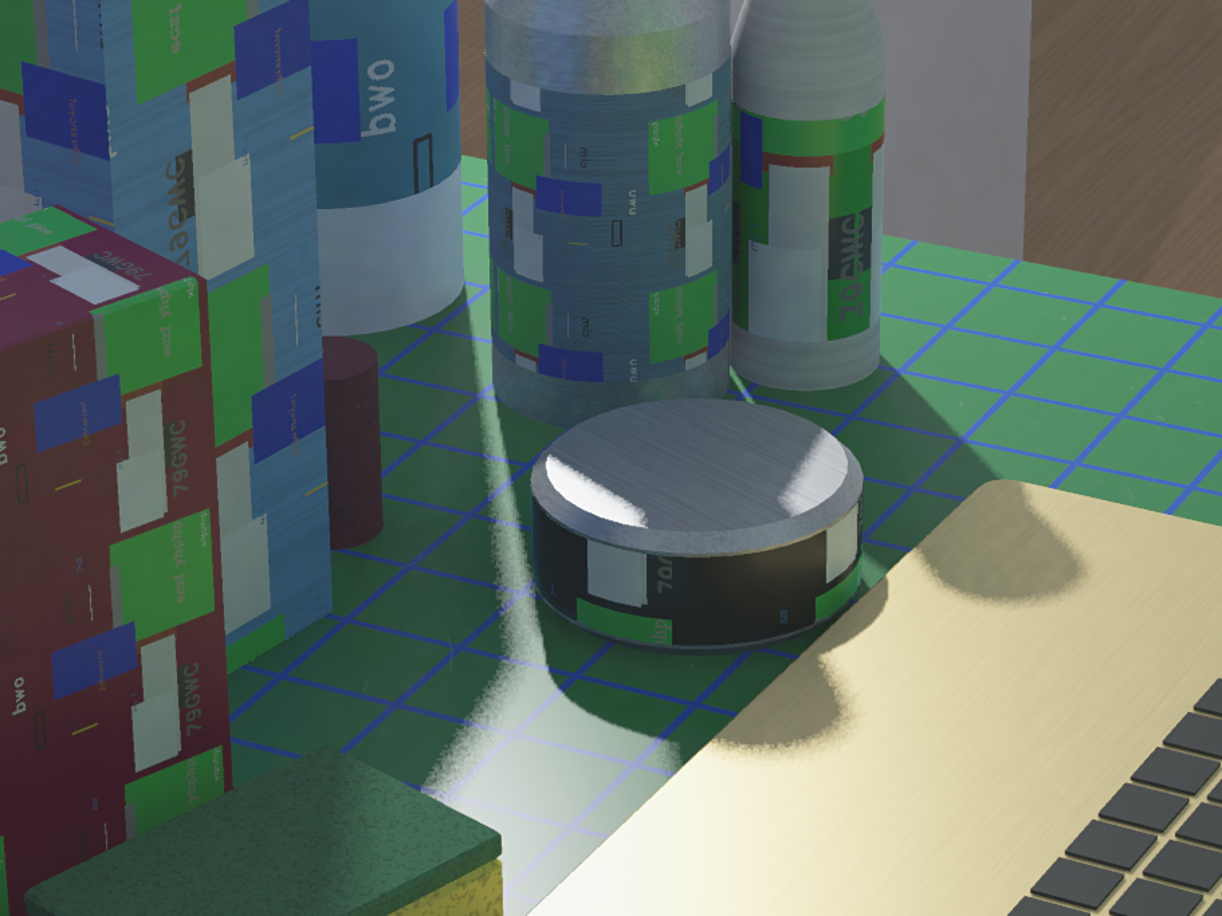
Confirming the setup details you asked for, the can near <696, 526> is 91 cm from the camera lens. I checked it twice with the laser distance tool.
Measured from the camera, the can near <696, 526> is 91 cm away.
